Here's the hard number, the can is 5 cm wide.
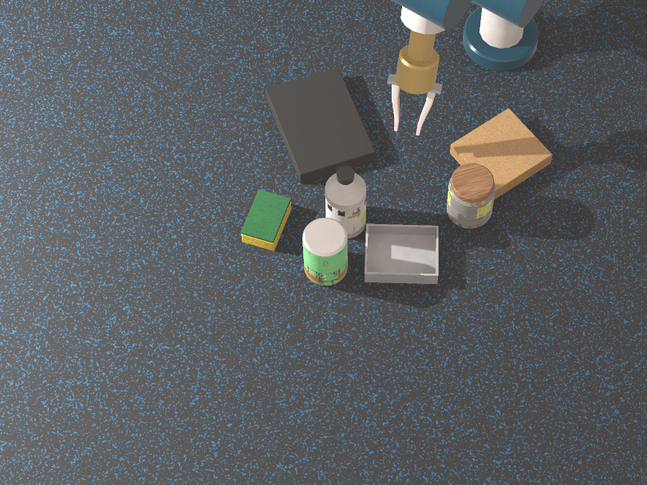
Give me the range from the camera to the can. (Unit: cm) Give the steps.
True size ≈ 5.0 cm (your figure)
Endpoints: (303, 251), (347, 251)
Size in pixels = 347 - 303 = 44 px
Focal length ≈ 1570 px
Depth = focal length · true size / size in pixels = 1570 · 5.0 / 44 = 178.4 cm
